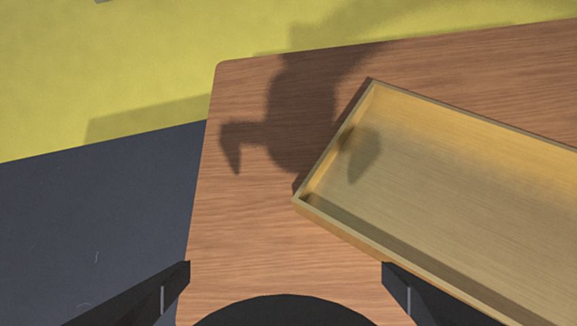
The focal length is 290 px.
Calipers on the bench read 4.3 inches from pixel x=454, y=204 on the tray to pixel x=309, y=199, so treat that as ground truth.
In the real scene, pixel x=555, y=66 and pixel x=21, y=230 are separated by 20.3 inches, point to point.
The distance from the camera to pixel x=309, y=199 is 9.3 inches.
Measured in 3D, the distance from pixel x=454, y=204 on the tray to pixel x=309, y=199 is 4.3 inches.
